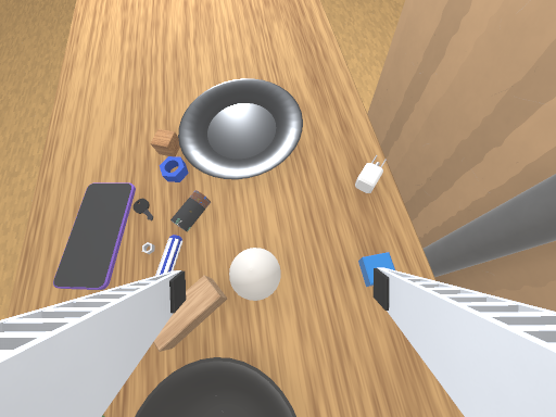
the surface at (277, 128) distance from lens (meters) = 0.39
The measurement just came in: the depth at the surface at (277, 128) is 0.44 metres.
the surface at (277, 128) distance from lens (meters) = 0.44
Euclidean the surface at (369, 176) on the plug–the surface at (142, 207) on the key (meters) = 0.34
